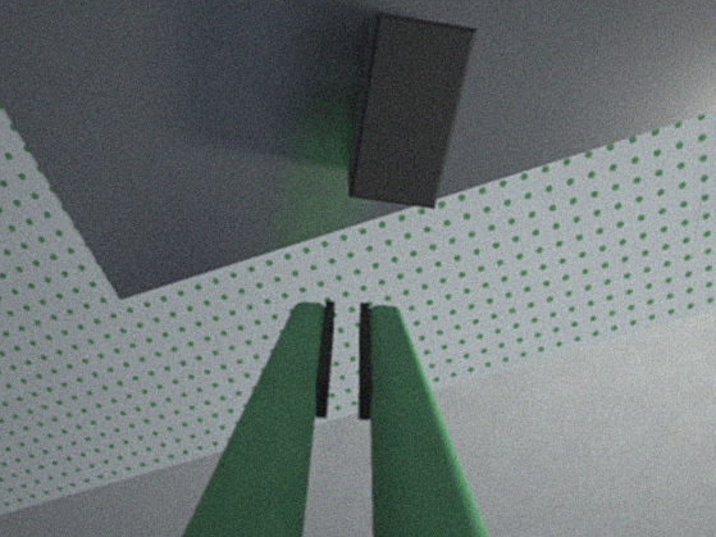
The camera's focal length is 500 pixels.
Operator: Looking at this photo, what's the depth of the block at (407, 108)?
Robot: Around 179 mm
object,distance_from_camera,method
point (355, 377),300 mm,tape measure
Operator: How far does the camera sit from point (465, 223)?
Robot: Around 260 mm
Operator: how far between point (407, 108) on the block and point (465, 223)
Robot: Around 87 mm
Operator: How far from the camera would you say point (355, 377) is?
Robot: 300 mm
